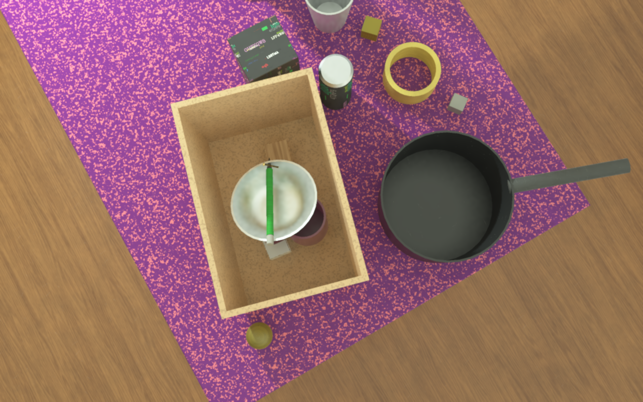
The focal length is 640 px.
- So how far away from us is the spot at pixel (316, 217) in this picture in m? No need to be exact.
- around 1.05 m
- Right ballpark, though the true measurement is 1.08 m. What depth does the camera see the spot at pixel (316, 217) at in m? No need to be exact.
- 1.08 m
